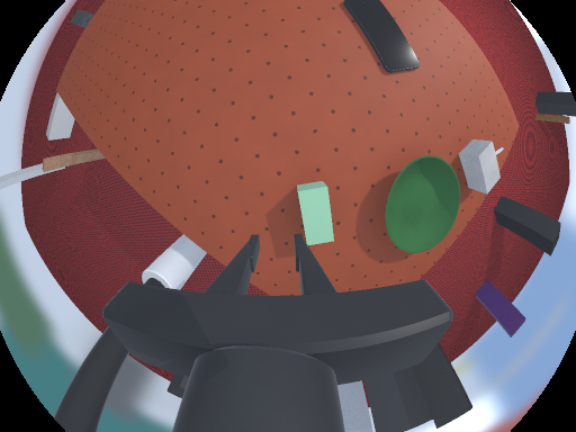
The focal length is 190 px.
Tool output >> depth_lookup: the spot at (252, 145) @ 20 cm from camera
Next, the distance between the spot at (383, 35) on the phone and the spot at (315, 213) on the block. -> Approx. 24 cm.
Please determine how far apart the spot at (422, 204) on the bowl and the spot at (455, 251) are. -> Approx. 115 cm.
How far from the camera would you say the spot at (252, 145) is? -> 20 cm.
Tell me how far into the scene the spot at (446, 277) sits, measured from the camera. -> Approx. 96.4 cm.
